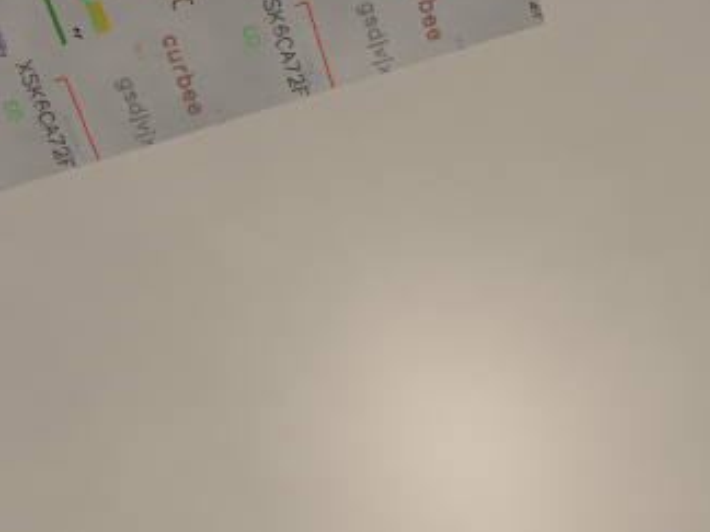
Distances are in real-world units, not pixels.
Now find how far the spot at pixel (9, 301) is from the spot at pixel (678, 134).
approximately 9.8 inches
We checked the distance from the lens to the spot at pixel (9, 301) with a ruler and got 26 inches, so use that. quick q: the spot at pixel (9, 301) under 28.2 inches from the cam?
yep
